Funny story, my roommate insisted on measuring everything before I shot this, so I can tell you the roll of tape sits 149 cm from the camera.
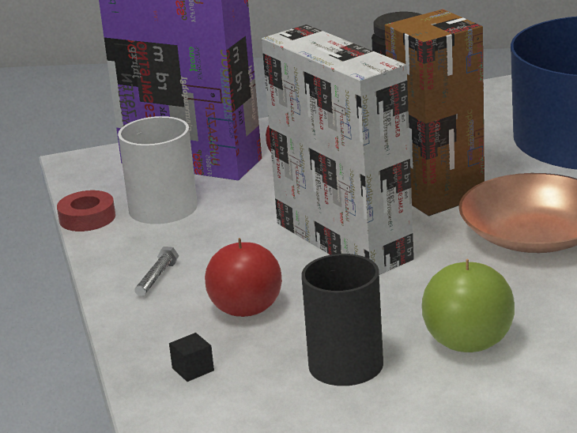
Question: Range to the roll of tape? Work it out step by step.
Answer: Distance from the camera = 149.0 cm (given)
Answer: 149.0 cm
